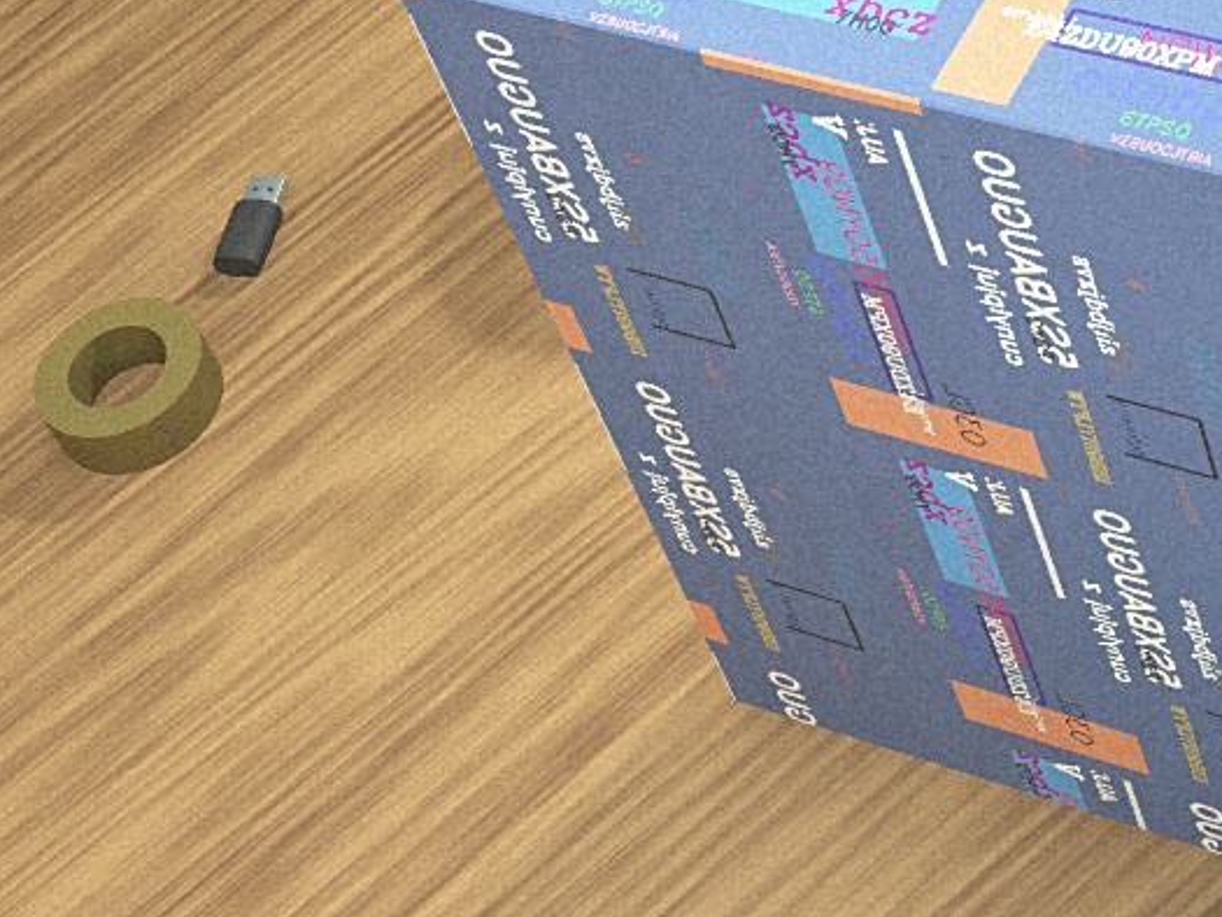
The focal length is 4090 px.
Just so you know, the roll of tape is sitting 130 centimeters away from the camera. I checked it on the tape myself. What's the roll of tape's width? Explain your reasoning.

Distance = 130.0 cm (your figure)
Edges: (54, 432), (204, 338)
Size in pixels = sqrt((204 - 54)^2 + (432 - 338)^2) = 177 px
Physical size = distance * size in pixels / focal length = 130.0 * 177 / 4090 = 5.6 cm
